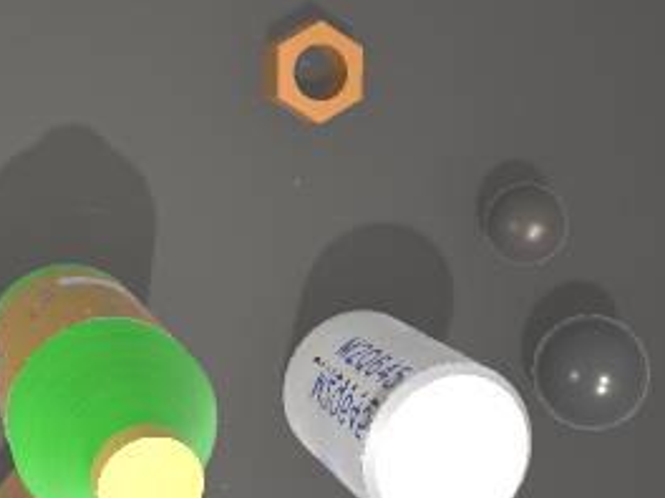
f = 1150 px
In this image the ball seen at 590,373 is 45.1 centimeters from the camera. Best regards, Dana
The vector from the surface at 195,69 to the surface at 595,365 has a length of 19.3 centimeters.
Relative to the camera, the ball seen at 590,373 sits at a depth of 45.1 centimeters.
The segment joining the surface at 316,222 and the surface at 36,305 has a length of 12.2 centimeters.
